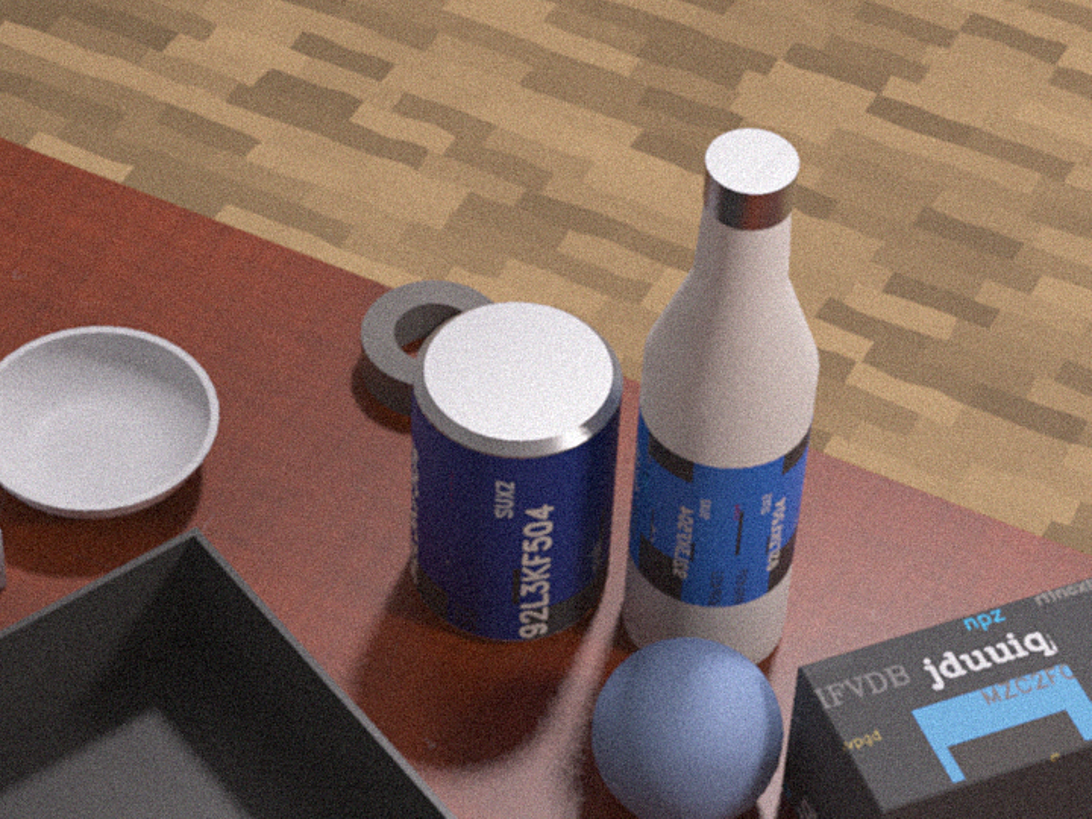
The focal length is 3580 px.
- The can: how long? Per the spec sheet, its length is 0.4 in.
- About 0.4 ft, going by the photo. Is 0.4 in a typo?
